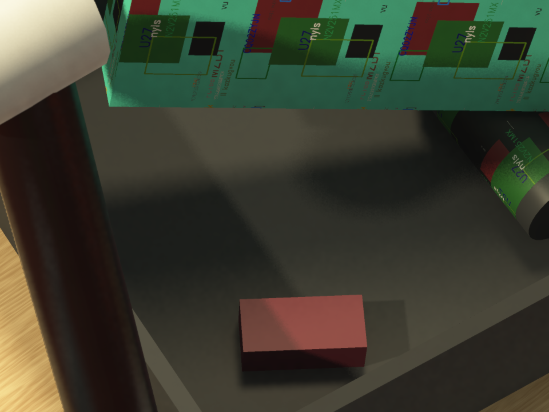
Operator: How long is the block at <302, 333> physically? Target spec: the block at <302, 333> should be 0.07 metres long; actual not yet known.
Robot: 0.08 metres.
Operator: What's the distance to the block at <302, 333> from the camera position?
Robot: 1.7 metres.
